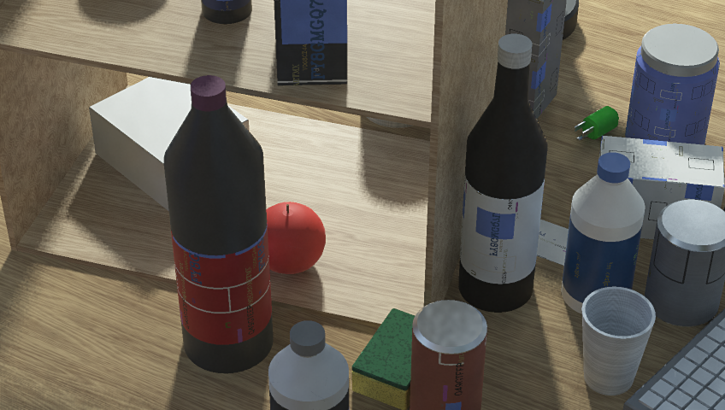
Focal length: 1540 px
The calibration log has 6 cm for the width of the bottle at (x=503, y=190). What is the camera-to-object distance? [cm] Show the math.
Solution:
True size = 6.0 cm (given)
Endpoints: (465, 169), (544, 176)
Size in the image = sqrt((544 - 465)**2 + (176 - 169)**2) = 79 px
Depth = focal length * true size / size in the image = 1540 * 6.0 / 79 = 117.0 cm
